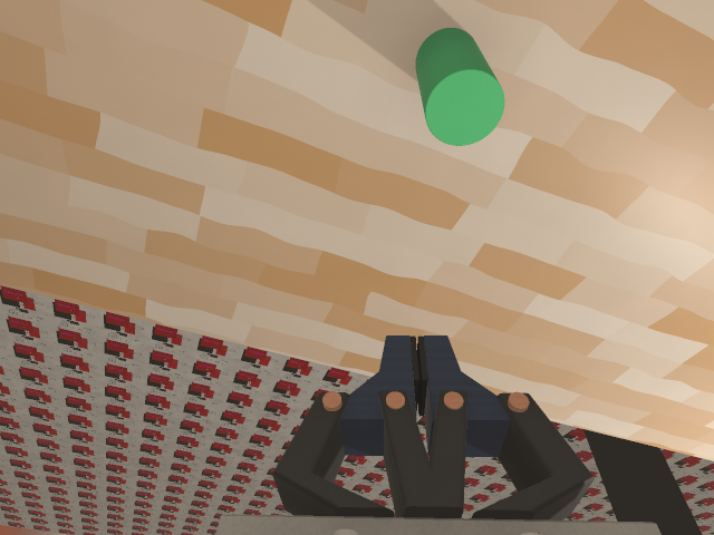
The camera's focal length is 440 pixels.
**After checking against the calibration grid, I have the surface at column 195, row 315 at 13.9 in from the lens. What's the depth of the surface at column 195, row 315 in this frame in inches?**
13.9 in

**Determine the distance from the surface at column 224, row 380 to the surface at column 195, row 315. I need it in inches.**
~61.1 in

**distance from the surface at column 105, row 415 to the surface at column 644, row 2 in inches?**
~92.8 in

